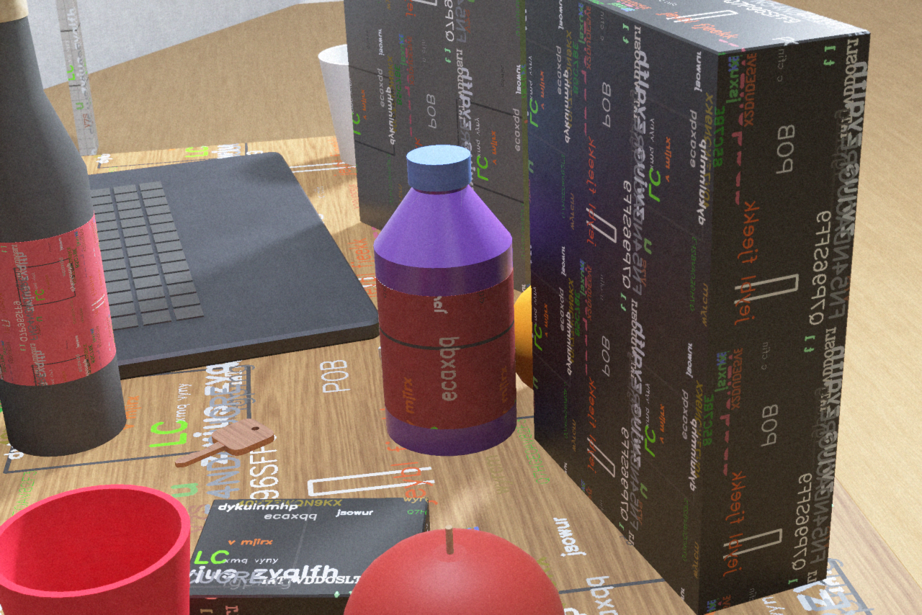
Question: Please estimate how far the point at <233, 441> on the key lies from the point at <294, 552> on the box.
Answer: 0.147 meters

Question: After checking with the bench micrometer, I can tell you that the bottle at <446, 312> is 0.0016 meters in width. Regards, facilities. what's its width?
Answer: About 0.065 meters, going by the photo. Is 0.0016 meters a typo?

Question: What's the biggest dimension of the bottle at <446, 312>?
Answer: 0.15 meters

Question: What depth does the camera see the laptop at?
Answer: 0.883 meters

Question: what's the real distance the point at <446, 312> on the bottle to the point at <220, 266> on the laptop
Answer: 0.282 meters

